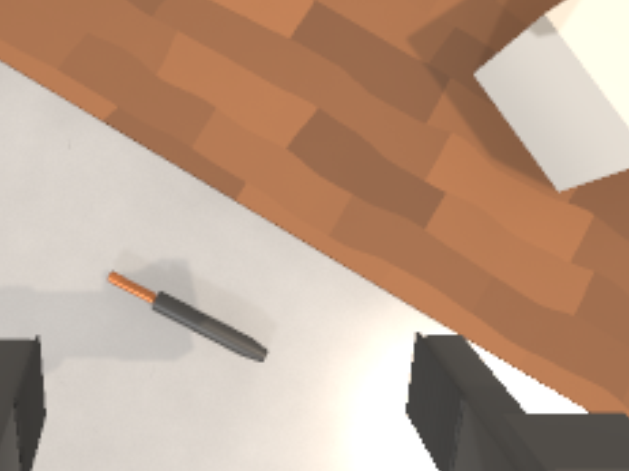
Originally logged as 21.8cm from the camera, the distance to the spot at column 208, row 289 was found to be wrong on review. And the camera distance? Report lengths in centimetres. 24.8cm
